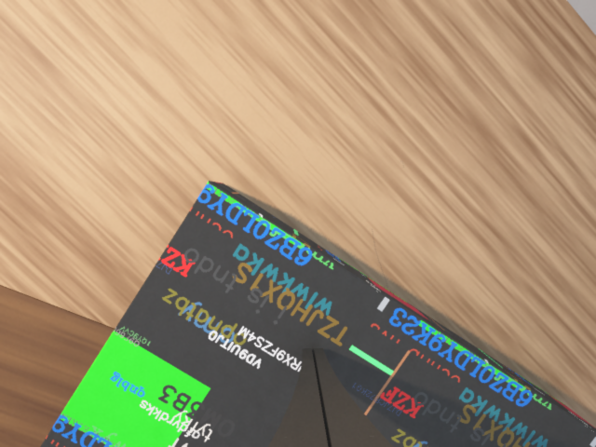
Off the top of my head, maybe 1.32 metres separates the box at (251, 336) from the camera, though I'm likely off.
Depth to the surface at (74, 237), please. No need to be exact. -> The z-distance from the camera to the surface at (74, 237) is 0.19 metres.
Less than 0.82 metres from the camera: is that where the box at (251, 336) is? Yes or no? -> Yes
